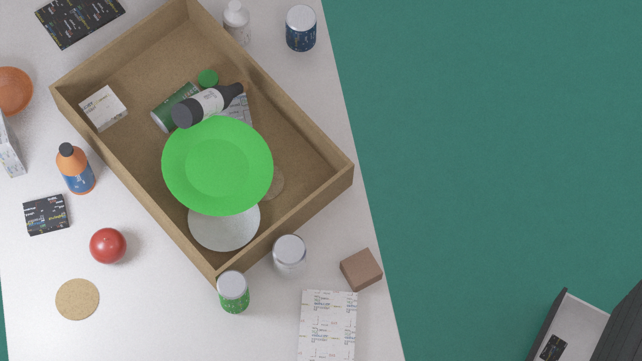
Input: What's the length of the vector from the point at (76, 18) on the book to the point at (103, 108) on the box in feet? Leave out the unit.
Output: 0.9
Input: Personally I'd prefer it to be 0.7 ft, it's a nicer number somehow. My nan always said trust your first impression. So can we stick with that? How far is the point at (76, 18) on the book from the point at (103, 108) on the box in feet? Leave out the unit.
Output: 0.9
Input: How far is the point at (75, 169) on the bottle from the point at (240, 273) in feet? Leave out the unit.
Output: 1.4
